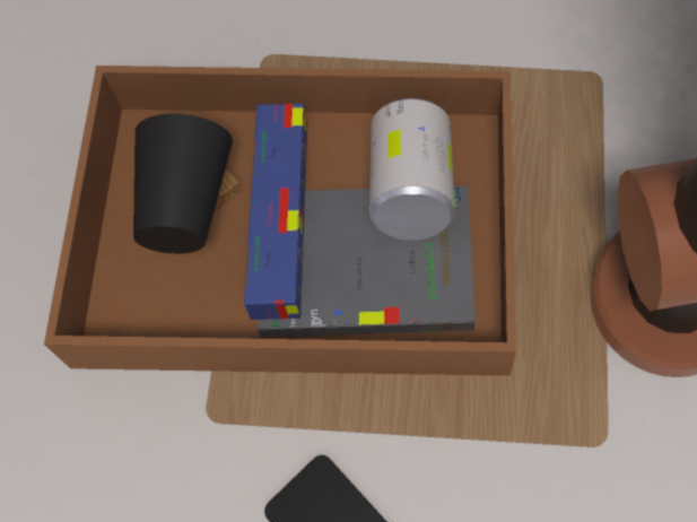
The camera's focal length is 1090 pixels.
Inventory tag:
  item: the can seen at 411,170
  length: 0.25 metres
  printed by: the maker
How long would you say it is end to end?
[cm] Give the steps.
Real span ≈ 25.0 cm, as given
No estimate is needed, so the answer is 25.0 cm.
